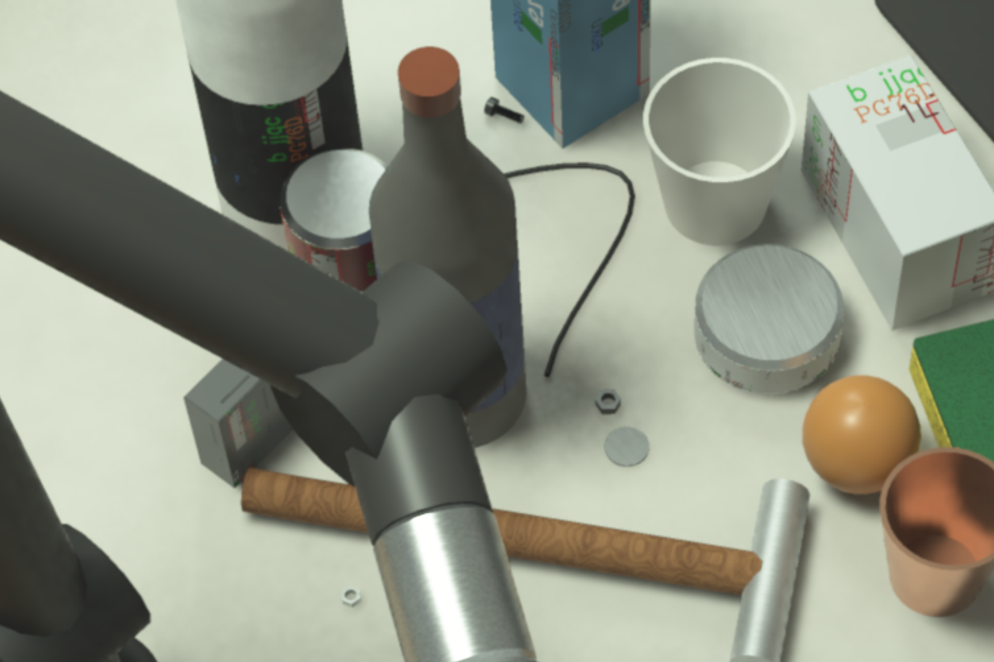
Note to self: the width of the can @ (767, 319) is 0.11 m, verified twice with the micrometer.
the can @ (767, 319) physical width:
0.11 m
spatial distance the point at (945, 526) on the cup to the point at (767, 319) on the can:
0.21 m
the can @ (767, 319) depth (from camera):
2.14 m
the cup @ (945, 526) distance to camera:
2.09 m
